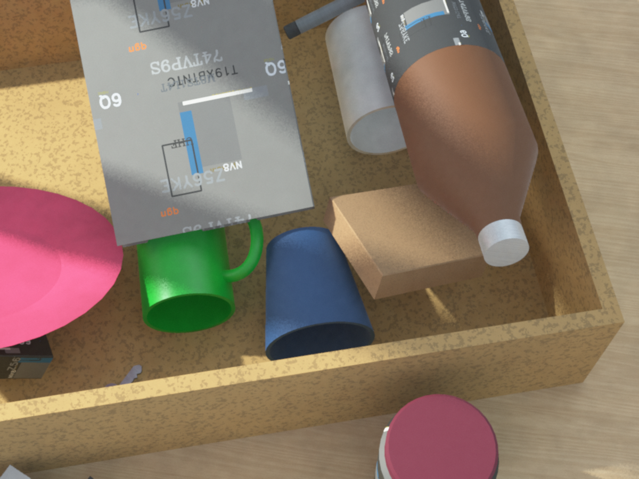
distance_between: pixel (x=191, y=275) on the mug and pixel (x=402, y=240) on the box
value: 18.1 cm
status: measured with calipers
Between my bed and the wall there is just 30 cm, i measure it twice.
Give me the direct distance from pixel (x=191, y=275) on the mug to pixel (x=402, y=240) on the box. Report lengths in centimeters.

18.1 centimetres

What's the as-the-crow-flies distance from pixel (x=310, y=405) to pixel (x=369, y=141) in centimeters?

30.2 centimetres

